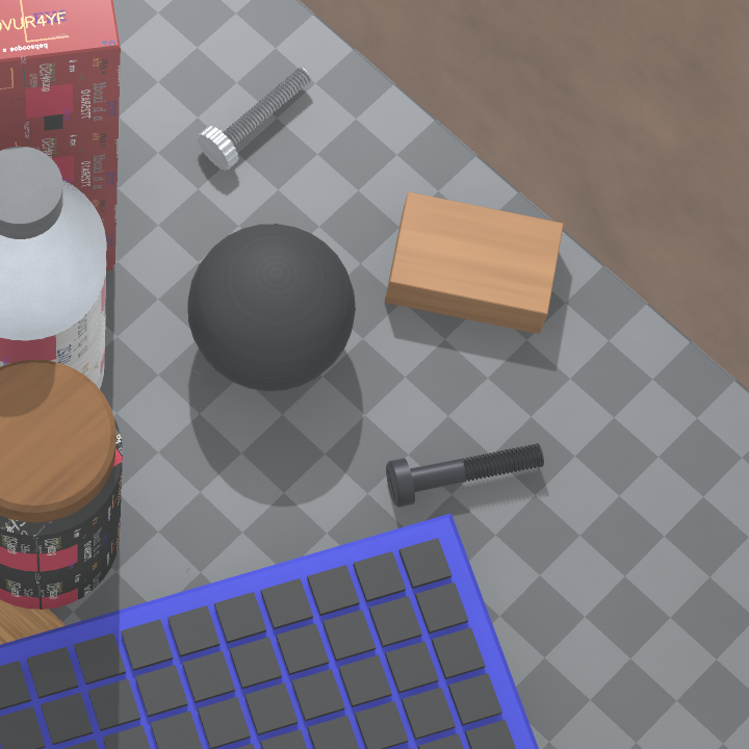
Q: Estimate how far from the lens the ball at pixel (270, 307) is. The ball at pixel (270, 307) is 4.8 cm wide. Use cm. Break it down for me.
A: Physical size ≈ 4.8 cm (given)
Endpoints: (190, 292), (353, 322)
Size in pixels = sqrt((353 - 190)^2 + (322 - 292)^2) = 166 px
Focal length ≈ 2640 px
Depth = focal length * physical size / size in pixels = 2640 * 4.8 / 166 = 76.3 cm
